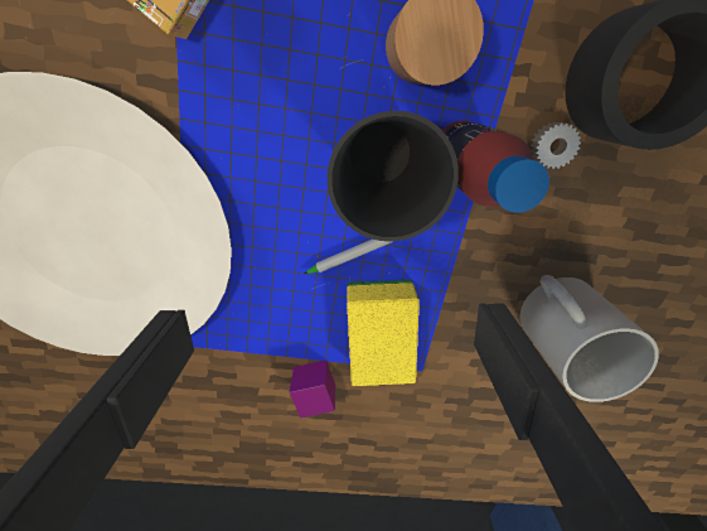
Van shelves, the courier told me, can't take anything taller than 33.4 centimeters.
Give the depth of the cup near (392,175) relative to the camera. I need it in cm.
The z-distance from the camera to the cup near (392,175) is 32.2 centimeters.
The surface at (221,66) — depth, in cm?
The surface at (221,66) is at a depth of 28.5 centimeters.
